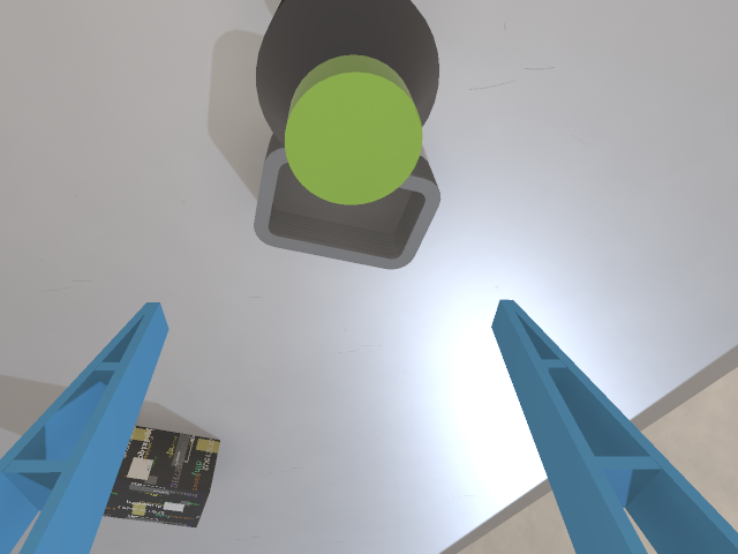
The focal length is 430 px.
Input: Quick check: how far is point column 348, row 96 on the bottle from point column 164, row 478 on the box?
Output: 40 cm.
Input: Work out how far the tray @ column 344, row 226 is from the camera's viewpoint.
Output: 26 cm.
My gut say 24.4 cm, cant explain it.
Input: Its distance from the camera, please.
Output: 26 cm.
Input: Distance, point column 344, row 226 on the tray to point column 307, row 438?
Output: 25.5 cm.
